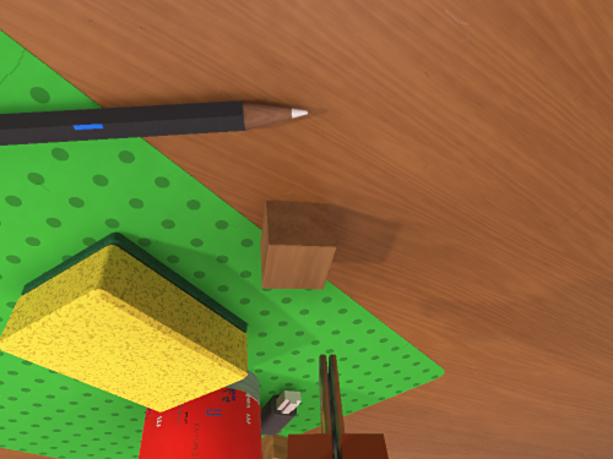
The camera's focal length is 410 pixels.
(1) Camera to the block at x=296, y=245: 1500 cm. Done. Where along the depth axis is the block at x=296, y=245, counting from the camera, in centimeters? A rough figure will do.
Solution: It looks closer to 14 cm, so I'd double-check that 1500 cm.
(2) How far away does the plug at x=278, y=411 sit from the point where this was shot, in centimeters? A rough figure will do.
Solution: 27 cm
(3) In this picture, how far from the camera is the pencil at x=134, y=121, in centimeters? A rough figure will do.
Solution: 12 cm
